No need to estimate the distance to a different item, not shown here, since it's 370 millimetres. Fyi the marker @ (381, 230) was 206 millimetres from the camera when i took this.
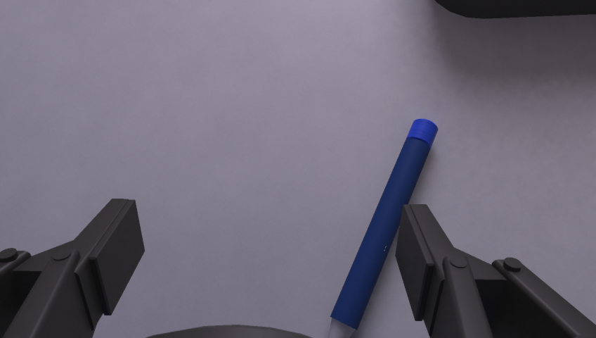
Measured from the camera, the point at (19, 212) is 235 millimetres away.
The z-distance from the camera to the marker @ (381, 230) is 206 millimetres.
